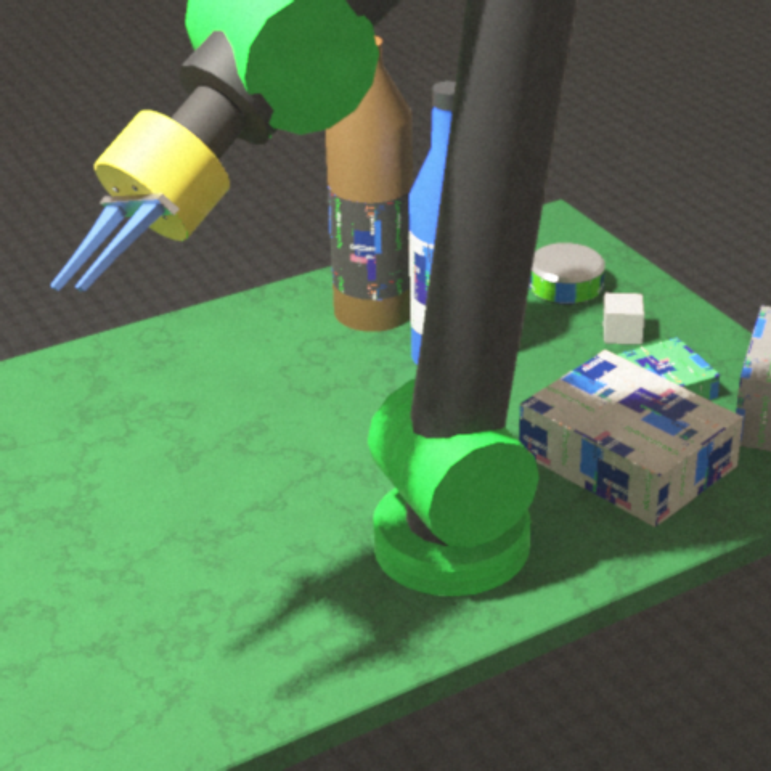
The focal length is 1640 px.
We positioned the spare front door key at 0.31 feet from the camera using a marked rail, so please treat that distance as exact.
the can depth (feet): 6
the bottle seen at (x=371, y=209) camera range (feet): 6
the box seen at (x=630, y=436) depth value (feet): 5
